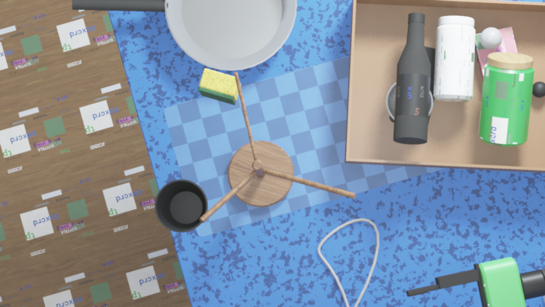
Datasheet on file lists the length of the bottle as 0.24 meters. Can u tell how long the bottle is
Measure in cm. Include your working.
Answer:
Actual size ≈ 24.0 cm (from the question)
There's nothing to calculate: the length is 24.0 cm.
